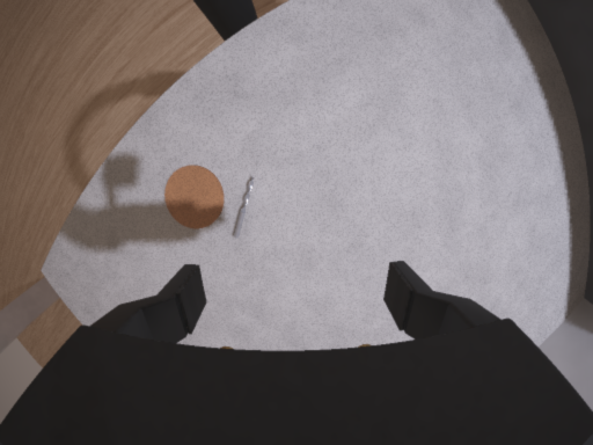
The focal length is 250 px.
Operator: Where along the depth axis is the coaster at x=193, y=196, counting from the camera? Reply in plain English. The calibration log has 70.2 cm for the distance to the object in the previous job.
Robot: The coaster at x=193, y=196 has a depth from the camera of 32.8 cm.
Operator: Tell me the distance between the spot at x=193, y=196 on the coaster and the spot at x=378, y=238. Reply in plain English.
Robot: A string stretched from the spot at x=193, y=196 on the coaster to the spot at x=378, y=238 would measure 26.5 cm.
